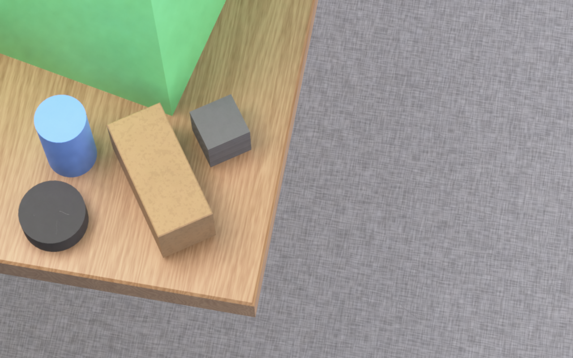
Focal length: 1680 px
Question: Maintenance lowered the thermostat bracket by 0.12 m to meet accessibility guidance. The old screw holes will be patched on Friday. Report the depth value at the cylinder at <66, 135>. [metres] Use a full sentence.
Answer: The distance from the camera to the cylinder at <66, 135> is 1.18 m.

